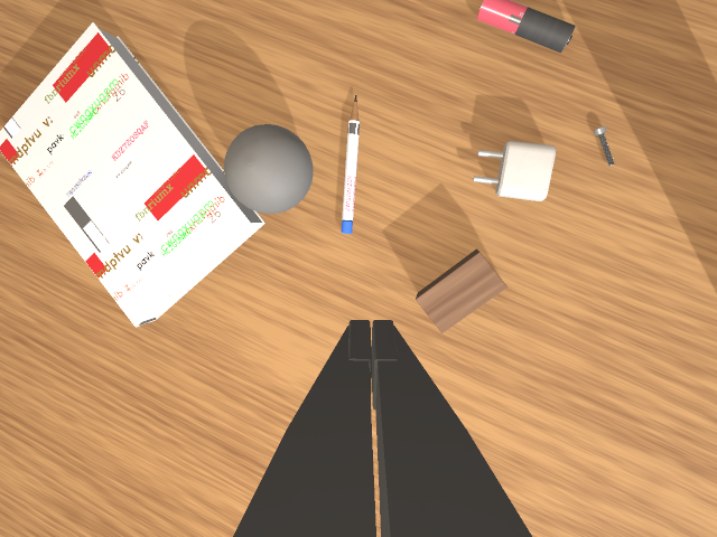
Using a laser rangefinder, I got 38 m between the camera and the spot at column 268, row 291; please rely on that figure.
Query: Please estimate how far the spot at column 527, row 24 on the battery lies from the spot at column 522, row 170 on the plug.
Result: 10.1 centimetres
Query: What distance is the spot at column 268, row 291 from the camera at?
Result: Roughly 38.2 centimetres. The 38 m figure must have the wrong number or unit.
